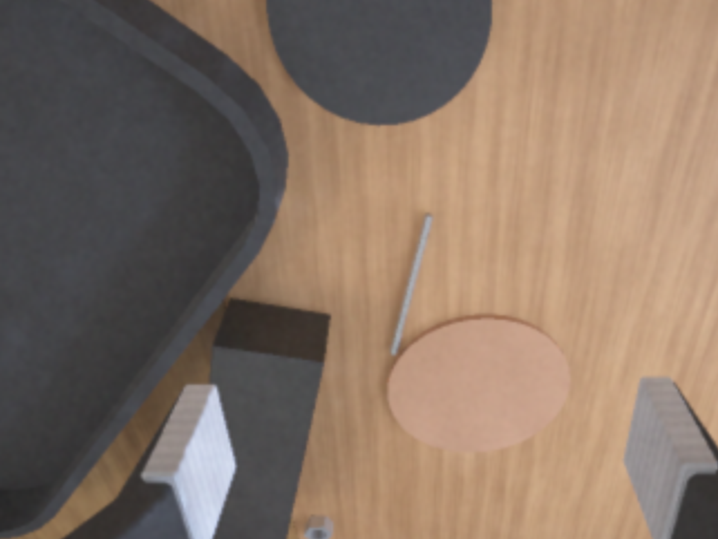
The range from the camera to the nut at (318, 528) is 39.4 cm.
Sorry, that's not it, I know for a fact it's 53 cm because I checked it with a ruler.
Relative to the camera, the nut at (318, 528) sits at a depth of 53 cm.
